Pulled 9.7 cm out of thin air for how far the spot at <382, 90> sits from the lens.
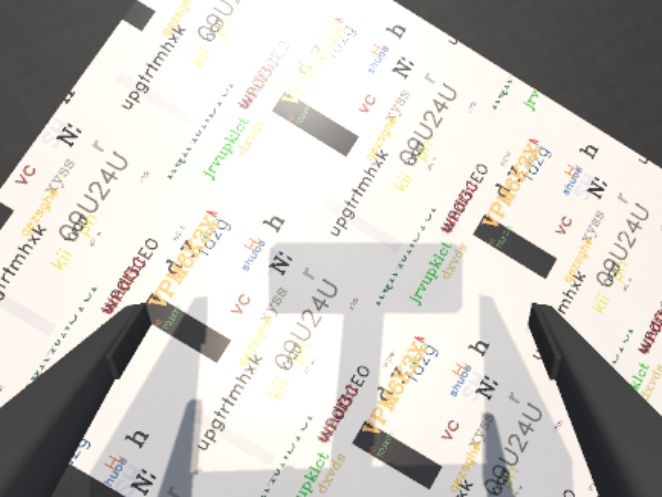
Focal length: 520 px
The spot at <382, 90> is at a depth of 20.3 cm.
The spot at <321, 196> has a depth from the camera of 19.8 cm.
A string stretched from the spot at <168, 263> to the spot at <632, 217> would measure 18 cm.
